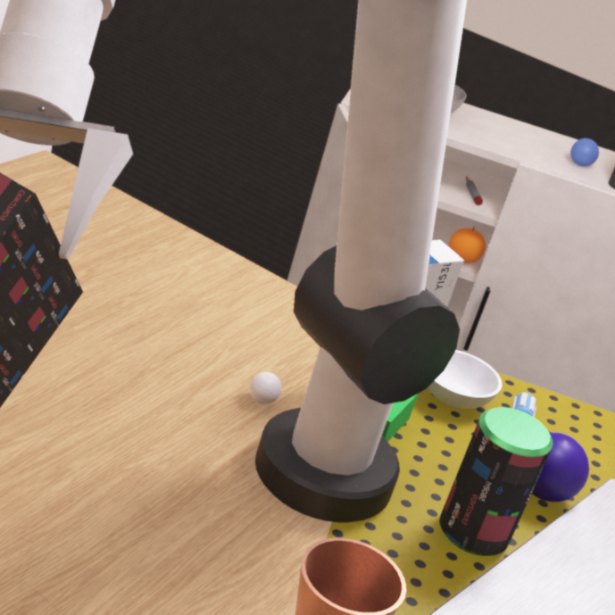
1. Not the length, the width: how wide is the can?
Roughly 2.5 inches
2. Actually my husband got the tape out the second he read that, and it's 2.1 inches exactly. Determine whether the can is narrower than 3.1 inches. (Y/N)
Y
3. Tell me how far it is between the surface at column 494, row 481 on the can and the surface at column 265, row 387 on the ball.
Roughly 8.4 inches
